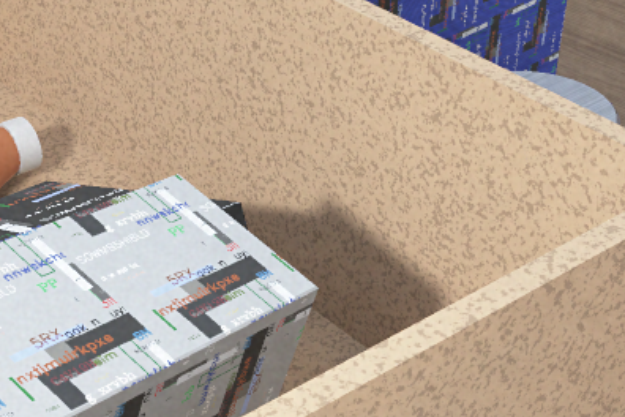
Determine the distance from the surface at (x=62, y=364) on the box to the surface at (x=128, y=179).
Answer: 389 mm
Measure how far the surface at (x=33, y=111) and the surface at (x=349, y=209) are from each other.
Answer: 291 mm
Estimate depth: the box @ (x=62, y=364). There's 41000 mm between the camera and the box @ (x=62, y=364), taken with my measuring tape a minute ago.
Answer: I think there's been a mix-up: it looks like 370 mm, not 41000 mm.
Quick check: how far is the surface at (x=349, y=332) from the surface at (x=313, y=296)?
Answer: 209 mm
